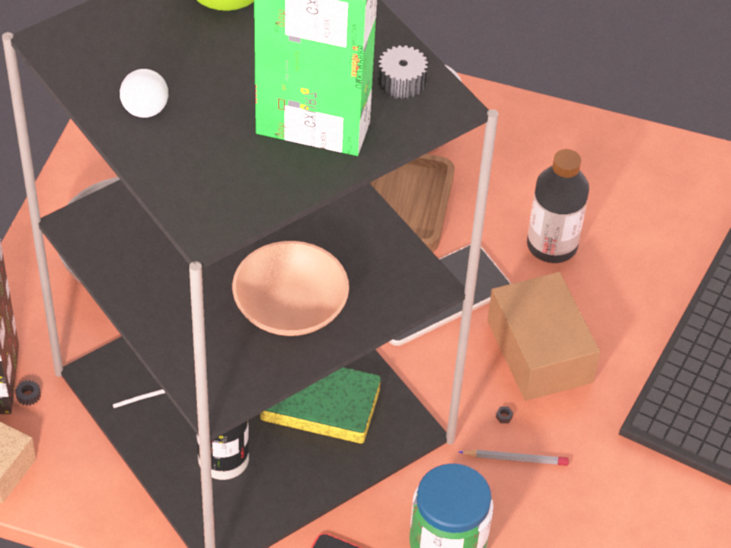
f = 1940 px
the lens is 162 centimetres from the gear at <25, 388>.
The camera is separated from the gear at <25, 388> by 162 centimetres.
